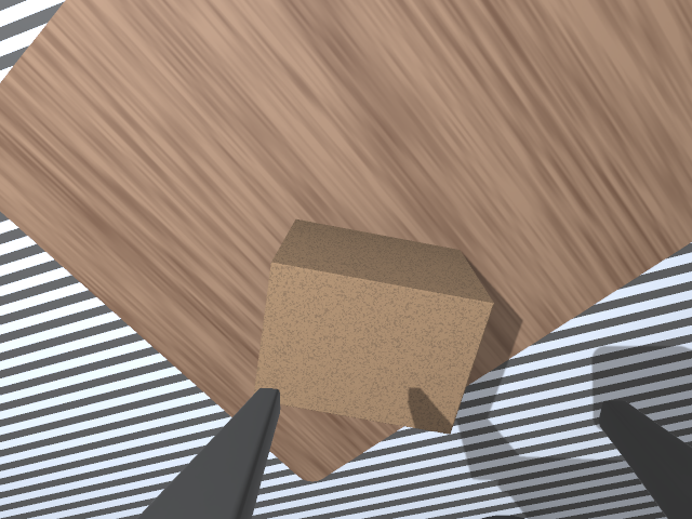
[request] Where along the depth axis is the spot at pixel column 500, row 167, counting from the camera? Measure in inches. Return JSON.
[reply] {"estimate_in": 10.8}
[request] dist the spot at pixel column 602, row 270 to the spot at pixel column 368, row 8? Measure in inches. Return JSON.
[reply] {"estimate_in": 8.9}
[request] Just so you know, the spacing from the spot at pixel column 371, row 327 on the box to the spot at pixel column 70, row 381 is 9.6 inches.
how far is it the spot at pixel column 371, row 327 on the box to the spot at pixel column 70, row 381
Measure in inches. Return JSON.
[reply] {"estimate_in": 9.6}
